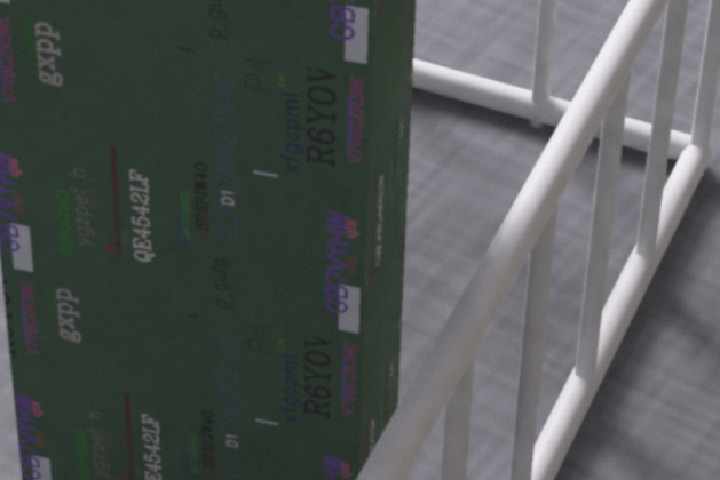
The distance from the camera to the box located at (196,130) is 19 inches.
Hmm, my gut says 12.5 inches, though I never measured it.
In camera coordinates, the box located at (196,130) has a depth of 19 inches.
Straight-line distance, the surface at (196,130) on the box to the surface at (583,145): 3.3 inches.
